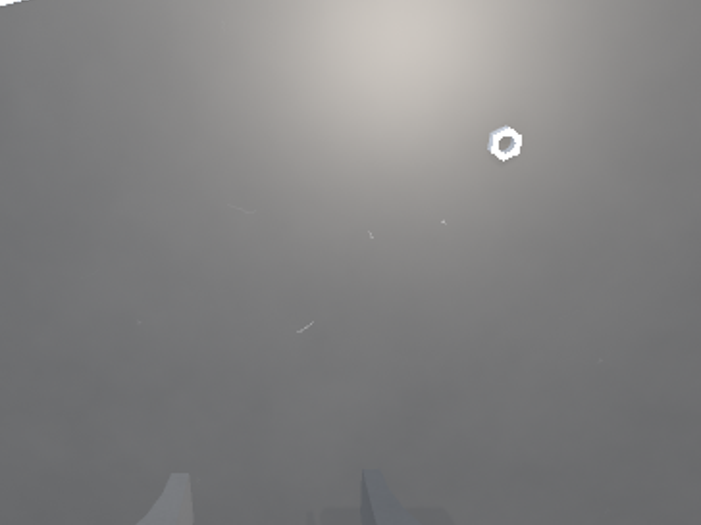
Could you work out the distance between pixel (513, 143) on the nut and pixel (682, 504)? Approx. 25.8 cm
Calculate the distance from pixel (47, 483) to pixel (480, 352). Approx. 26.5 cm
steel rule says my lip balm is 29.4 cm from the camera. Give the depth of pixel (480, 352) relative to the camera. Approx. 38.1 cm
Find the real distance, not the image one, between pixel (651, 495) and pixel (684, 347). Approx. 10.2 cm
